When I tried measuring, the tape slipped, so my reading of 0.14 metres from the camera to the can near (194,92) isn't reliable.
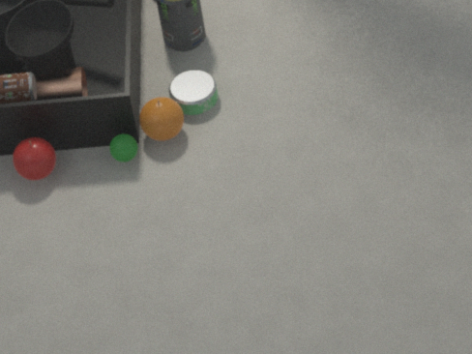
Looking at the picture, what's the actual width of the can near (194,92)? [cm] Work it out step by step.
Distance from the camera ≈ 396.8 cm
Endpoints: (169, 92), (217, 92)
Size in the image = 217 − 169 = 48 px
Focal length ≈ 2250 px
Physical size = distance from the camera × size in the image ÷ focal length = 396.8 × 48 ÷ 2250 = 8.5 cm
